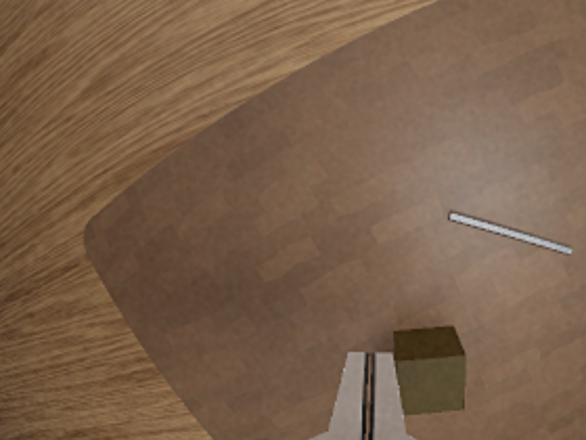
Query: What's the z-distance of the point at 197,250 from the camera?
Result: 0.171 m
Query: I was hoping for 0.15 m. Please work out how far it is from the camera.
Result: 0.171 m
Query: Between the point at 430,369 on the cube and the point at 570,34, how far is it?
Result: 0.15 m
